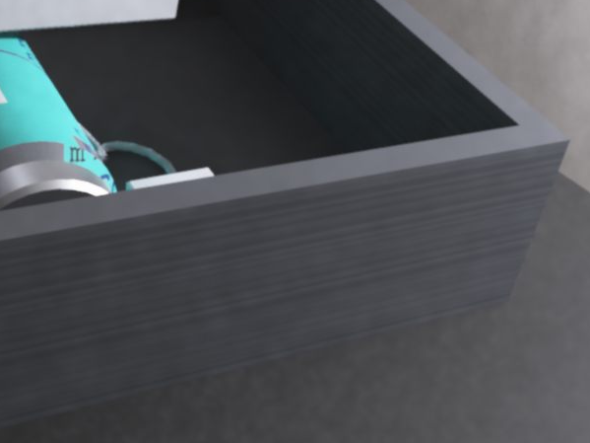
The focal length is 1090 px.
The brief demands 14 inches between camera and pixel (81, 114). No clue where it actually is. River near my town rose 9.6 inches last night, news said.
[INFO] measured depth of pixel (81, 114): 18.9 inches
